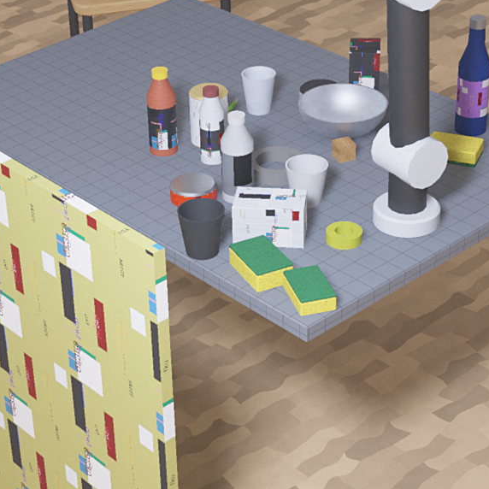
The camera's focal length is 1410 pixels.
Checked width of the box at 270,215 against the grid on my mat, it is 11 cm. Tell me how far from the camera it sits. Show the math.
Actual size ≈ 11.0 cm, as given
Opposite edges: (268, 238), (270, 188)
Size in the image = √((270 − 268)² + (238 − 188)²) = 50 px
Distance = focal length × actual size / size in the image = 1410 × 11.0 / 50 = 310.2 cm
